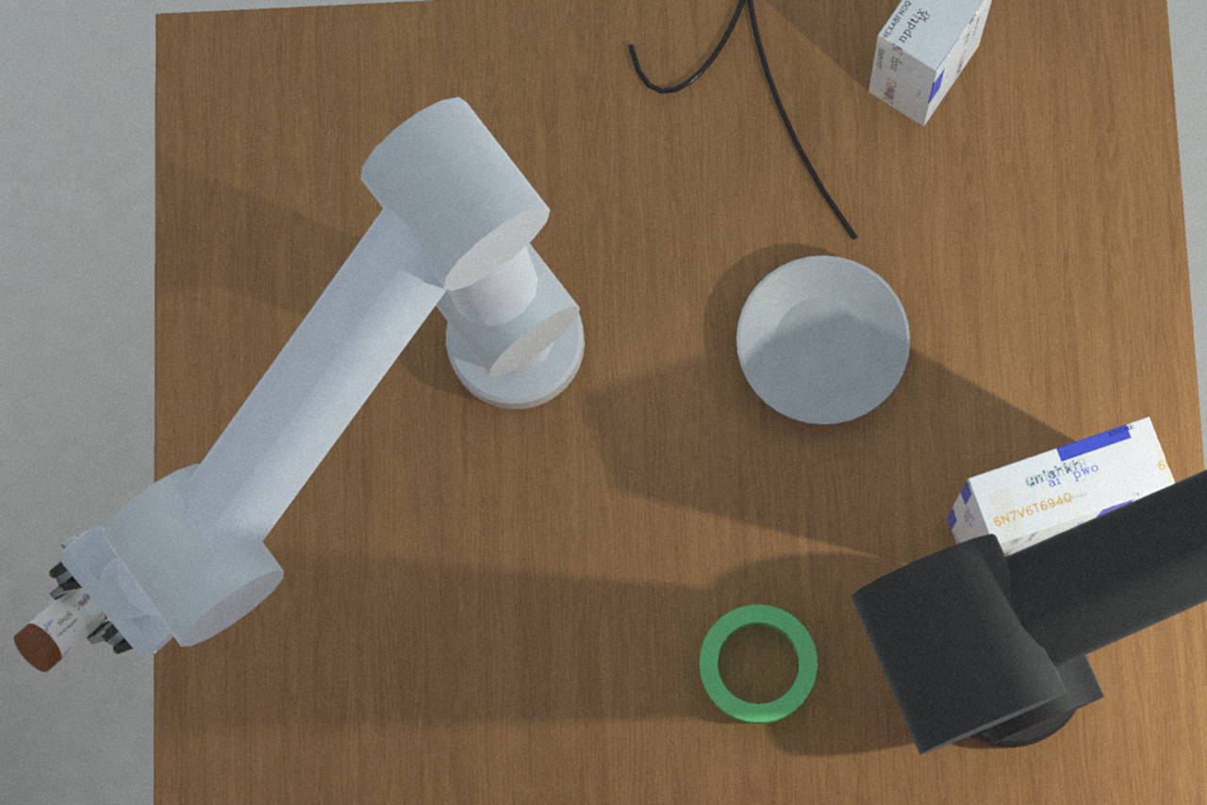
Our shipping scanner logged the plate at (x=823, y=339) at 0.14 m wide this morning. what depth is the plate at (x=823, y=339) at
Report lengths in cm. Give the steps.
Actual size ≈ 14.0 cm (your figure)
Opposite edges: (746, 301), (900, 378)
Apparent size = √((900 - 746)² + (378 - 301)²) = 172 px
Focal length ≈ 2550 px
Depth = focal length · actual size / apparent size = 2550 · 14.0 / 172 = 207.6 cm
